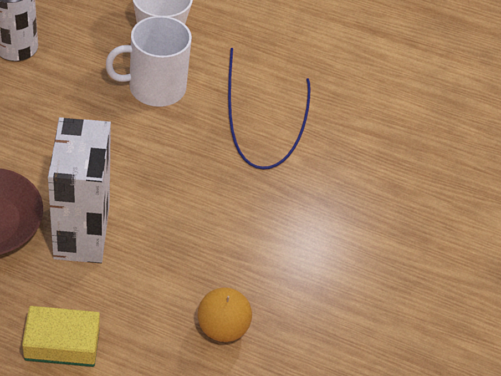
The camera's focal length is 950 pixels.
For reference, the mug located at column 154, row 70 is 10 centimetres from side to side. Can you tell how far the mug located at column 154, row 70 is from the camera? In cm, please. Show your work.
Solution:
Actual span: about 10.0 cm (your figure)
Edges: (131, 37), (186, 83)
Span in pixels = sqrt((186 - 131)^2 + (83 - 37)^2) = 72 px
Depth = focal length * actual span / span in pixels = 950 * 10.0 / 72 = 131.9 cm
